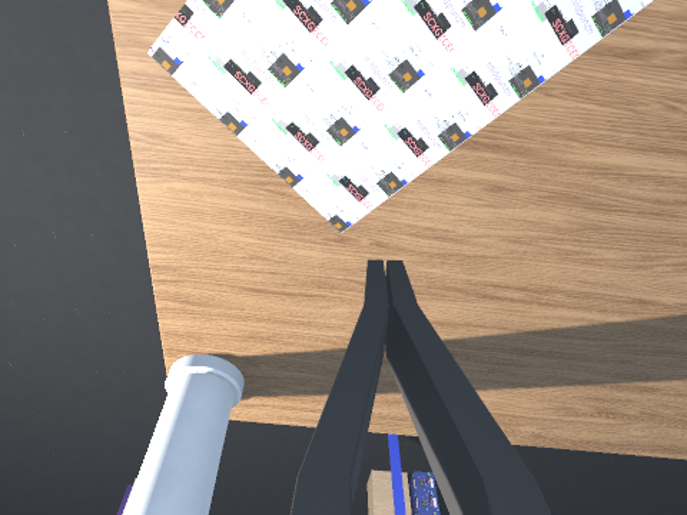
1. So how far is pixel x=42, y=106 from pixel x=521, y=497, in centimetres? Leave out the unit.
150
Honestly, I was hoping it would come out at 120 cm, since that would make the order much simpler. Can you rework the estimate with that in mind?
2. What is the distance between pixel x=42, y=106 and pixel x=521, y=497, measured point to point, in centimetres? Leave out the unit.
150
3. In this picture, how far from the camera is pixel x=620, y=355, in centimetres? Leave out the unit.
51.4
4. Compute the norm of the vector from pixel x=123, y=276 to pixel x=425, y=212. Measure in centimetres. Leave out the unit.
146.5
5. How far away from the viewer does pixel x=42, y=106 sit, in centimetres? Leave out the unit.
121.7
